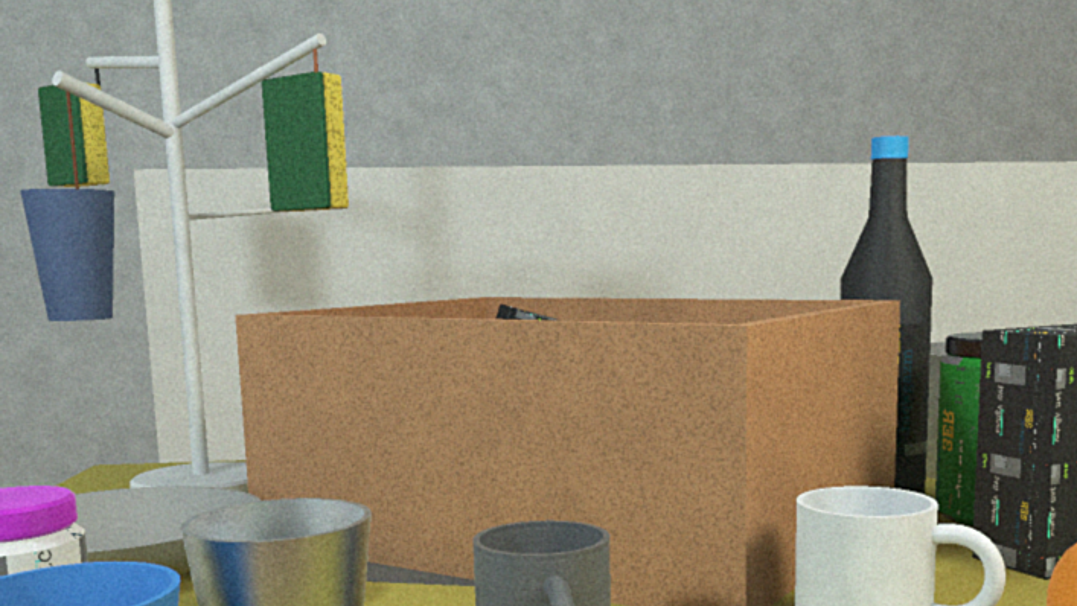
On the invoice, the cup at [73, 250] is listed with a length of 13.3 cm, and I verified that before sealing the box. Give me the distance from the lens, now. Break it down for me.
Physical span = 13.3 cm (as stated)
Opposite edges: (67, 189), (67, 320)
Span in the image = 320 - 189 = 131 px
Focal length: about 1090 px
Depth = focal length * physical span / span in the image = 1090 * 13.3 / 131 = 110.7 cm
